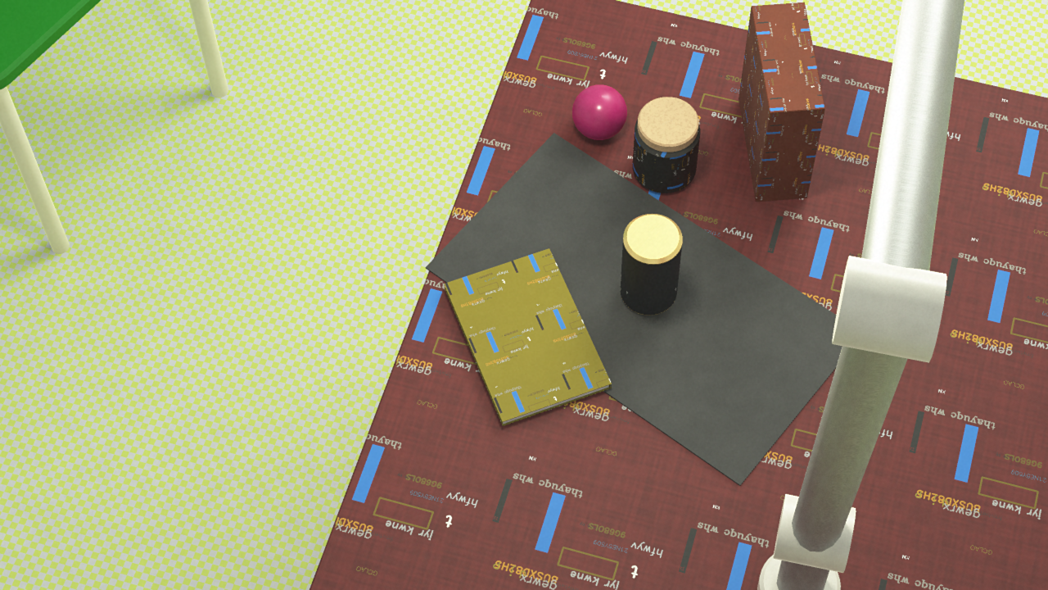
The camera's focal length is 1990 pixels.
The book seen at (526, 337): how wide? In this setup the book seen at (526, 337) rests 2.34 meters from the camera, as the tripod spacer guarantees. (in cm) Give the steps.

Depth: about 234.0 cm (given)
Edge pixels: (474, 358), (579, 313)
Apparent size = sqrt((579 - 474)^2 + (358 - 313)^2) = 114 px
True size = depth * apparent size / focal length = 234.0 * 114 / 1990 = 13.4 cm
